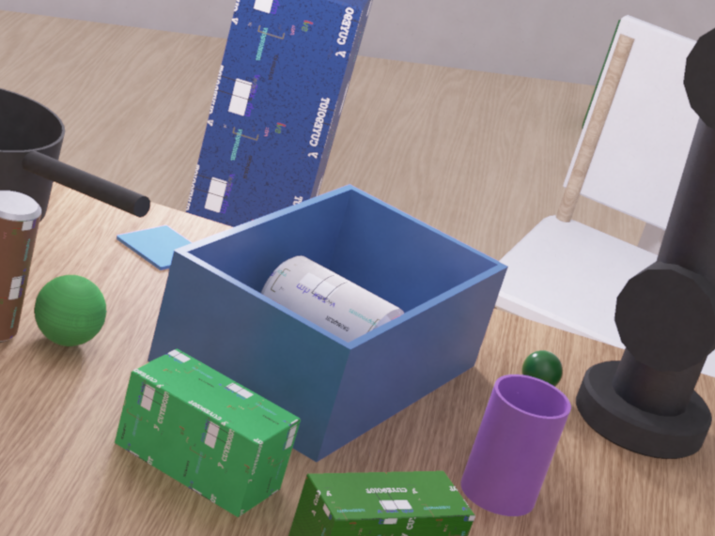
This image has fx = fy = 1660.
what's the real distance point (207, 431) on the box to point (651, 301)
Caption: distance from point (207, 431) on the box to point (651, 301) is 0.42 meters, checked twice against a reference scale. 0.42 meters
